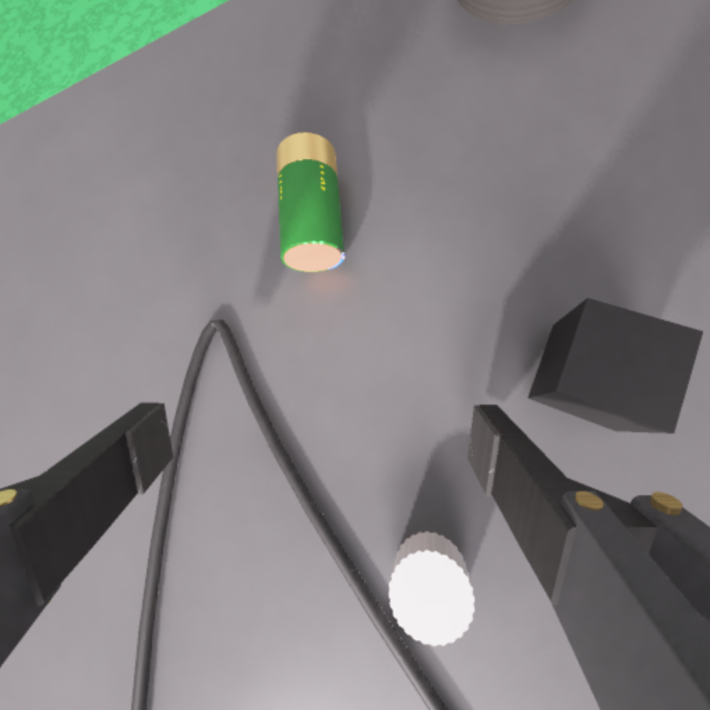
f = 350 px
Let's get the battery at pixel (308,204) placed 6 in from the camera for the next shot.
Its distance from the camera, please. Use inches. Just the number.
5
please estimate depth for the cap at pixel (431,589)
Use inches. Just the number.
4
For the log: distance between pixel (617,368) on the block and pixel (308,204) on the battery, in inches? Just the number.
5
